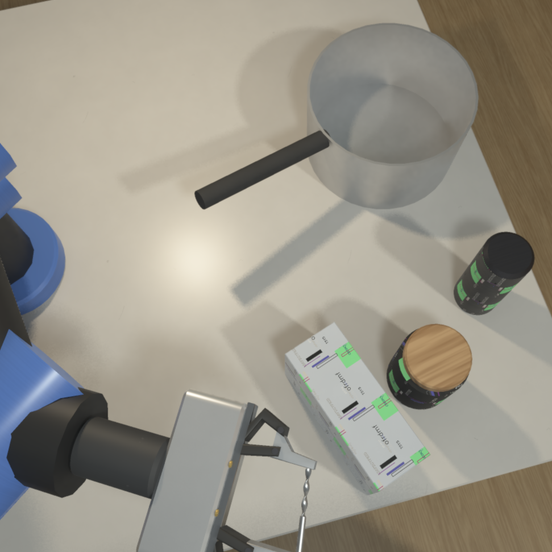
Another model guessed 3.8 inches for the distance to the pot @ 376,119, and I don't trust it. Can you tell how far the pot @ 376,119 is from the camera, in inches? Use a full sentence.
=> The pot @ 376,119 sits 35 inches from the camera.
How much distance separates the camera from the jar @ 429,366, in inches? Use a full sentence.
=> Seen from the camera, the jar @ 429,366 lies at a depth of 26 inches.
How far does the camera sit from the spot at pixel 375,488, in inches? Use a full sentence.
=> Relative to the camera, the spot at pixel 375,488 sits at a depth of 25.2 inches.
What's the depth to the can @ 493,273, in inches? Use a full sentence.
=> The z-distance from the camera to the can @ 493,273 is 26.6 inches.
